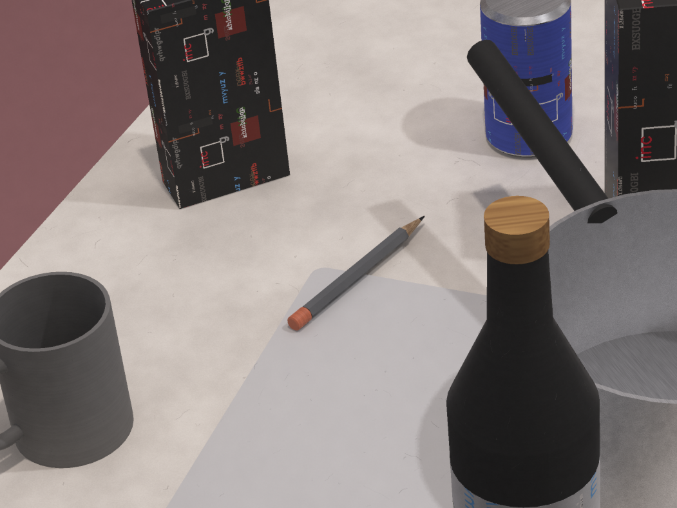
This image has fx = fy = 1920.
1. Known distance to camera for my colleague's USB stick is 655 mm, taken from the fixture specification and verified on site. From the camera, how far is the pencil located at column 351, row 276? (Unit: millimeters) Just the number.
1329
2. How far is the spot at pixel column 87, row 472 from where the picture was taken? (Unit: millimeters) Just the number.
1213
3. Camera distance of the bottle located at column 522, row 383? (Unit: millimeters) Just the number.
914
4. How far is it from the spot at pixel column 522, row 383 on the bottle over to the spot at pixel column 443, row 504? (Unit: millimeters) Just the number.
264
